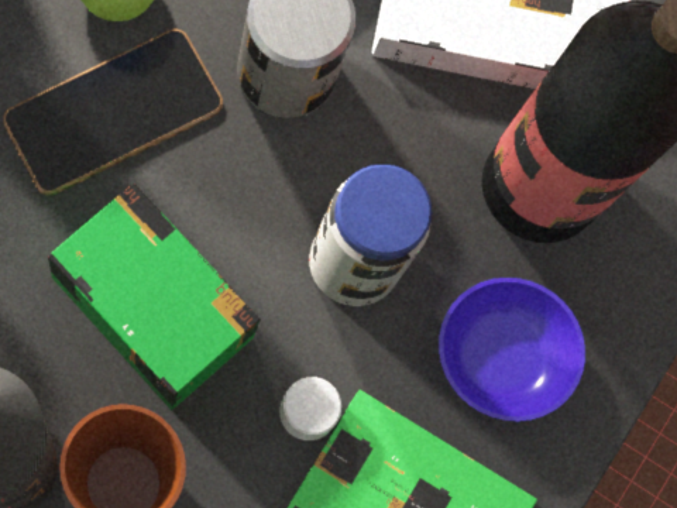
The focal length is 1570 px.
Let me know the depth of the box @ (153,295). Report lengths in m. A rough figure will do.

1.06 m

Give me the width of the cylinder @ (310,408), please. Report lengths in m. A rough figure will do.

0.04 m

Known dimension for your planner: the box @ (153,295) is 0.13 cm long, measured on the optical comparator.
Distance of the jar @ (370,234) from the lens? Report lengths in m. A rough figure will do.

0.99 m

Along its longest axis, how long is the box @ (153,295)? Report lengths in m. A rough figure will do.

It looks closer to 0.13 m, so I'd double-check that 0.13 cm.

